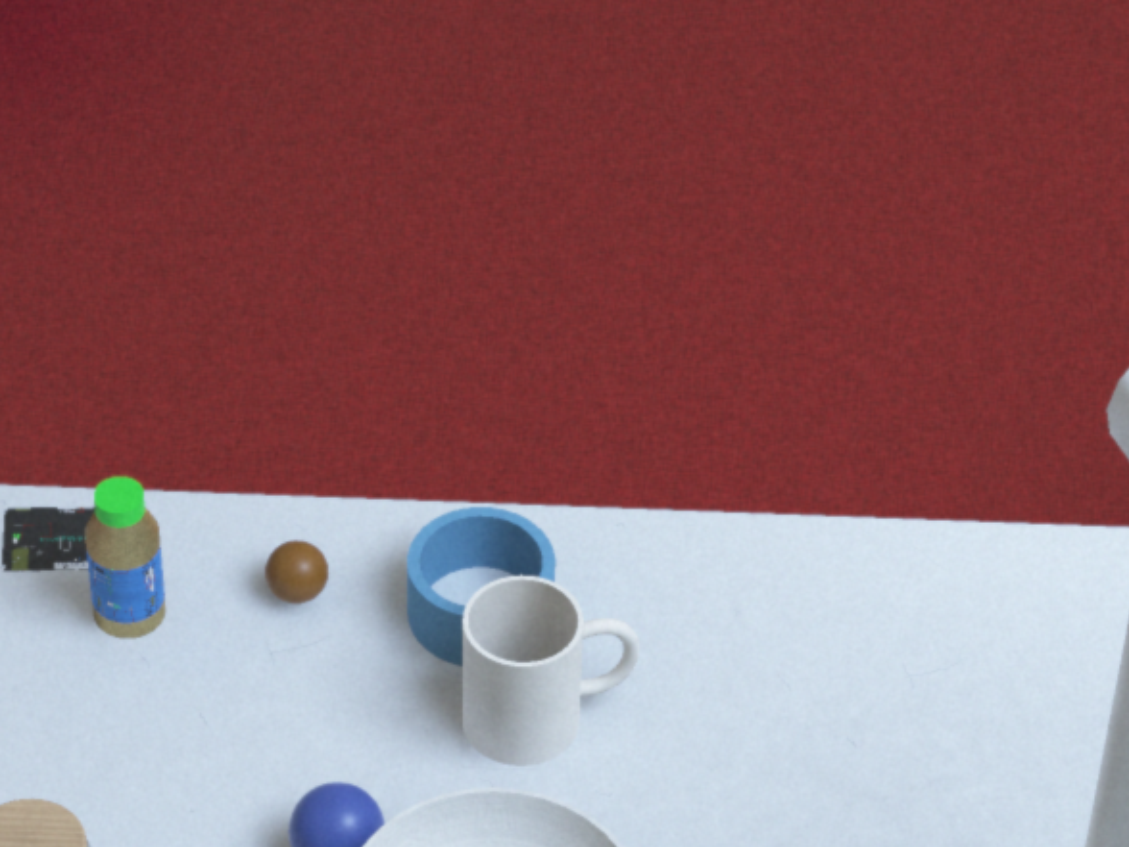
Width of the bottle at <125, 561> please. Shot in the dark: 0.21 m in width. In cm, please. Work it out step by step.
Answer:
Distance from the camera ≈ 227.0 cm
Edges: (89, 561), (160, 554)
Size in the image = √((160 - 89)² + (561 - 554)²) = 71 px
Focal length ≈ 3740 px
True size = distance from the camera × size in the image / focal length = 227.0 × 71 / 3740 = 4.3 cm
